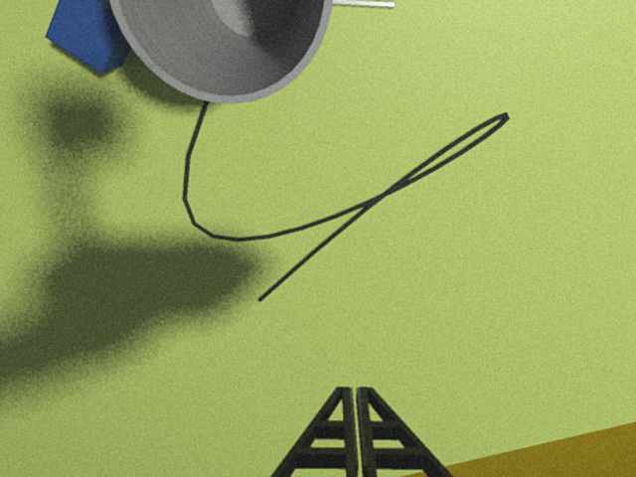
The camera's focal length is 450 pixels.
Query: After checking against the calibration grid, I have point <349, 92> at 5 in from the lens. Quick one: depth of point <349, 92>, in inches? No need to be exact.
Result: 5 in
